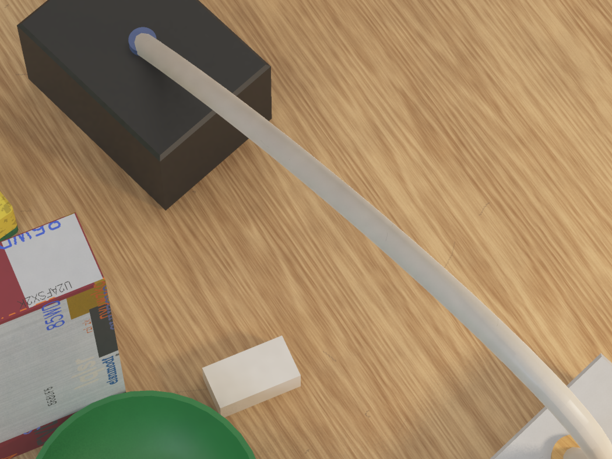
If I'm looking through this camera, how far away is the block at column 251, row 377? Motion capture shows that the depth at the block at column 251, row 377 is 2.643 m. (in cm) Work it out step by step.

Distance from the camera = 264.3 cm, as given
There's nothing to calculate: the depth is 264.3 cm.
